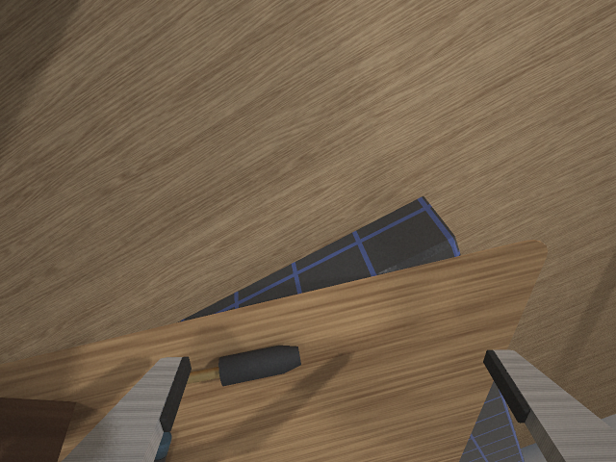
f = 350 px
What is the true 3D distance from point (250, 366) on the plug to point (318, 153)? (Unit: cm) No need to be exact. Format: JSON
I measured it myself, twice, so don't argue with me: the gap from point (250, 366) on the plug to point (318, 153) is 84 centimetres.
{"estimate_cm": 84}
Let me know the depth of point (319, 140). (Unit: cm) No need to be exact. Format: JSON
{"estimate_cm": 89}
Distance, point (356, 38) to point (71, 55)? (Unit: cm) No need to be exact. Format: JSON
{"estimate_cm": 57}
